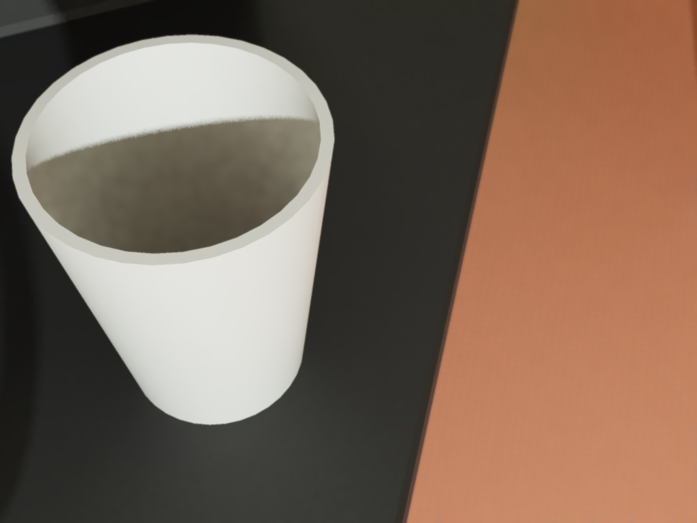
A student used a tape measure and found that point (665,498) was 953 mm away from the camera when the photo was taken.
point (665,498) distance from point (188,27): 760 mm
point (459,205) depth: 319 mm
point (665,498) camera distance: 953 mm
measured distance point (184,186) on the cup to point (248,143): 25 mm
